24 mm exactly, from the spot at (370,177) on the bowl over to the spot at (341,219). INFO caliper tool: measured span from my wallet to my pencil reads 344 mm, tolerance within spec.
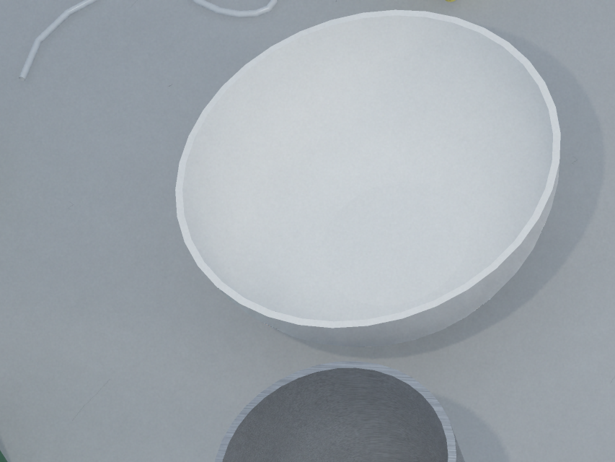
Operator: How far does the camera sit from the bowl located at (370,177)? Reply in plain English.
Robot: That's 1113 mm.
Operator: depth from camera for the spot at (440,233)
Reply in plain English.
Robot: The depth is 1088 mm.
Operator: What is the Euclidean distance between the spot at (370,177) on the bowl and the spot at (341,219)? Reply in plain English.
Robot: 24 mm
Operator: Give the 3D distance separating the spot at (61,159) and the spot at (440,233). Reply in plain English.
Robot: I get 190 mm.
